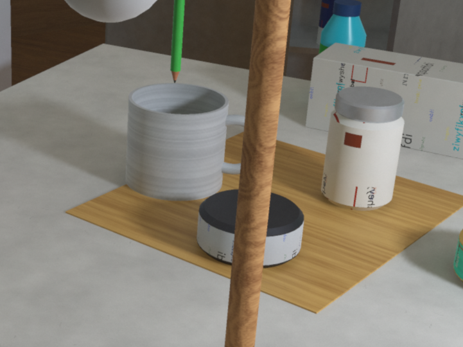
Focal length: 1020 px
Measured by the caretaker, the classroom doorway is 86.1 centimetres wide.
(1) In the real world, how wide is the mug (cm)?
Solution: 8.8 centimetres
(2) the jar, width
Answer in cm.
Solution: 6.2 centimetres
